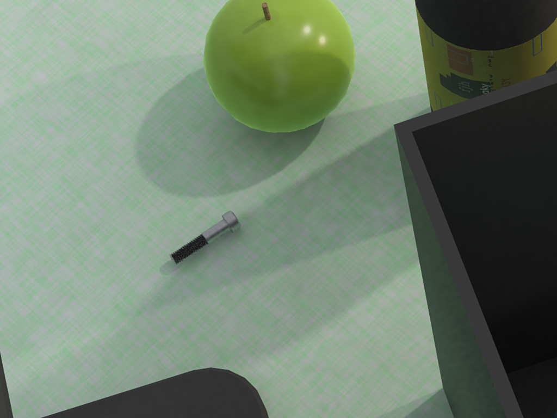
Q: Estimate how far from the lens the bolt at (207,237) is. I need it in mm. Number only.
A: 749
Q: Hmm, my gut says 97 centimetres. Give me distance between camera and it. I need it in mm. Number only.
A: 749
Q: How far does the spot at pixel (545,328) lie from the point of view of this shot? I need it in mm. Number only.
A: 673
